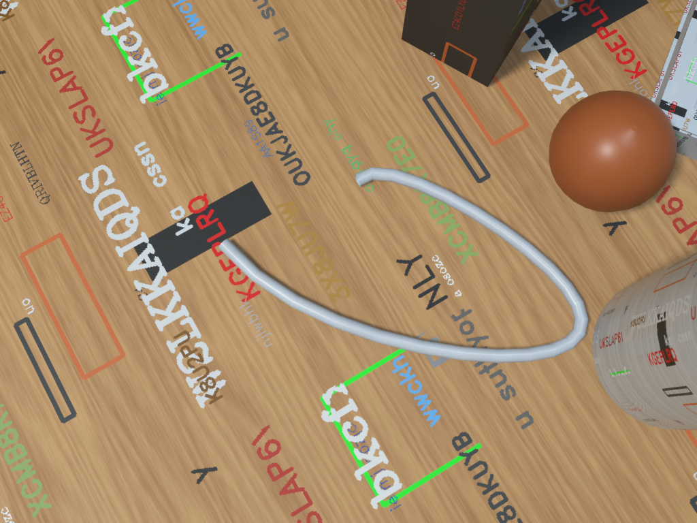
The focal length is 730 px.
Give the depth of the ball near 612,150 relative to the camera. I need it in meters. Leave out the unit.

0.318

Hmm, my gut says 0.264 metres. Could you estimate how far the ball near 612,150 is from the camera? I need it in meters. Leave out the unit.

0.318

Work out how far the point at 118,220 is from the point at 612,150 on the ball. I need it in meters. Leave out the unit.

0.237

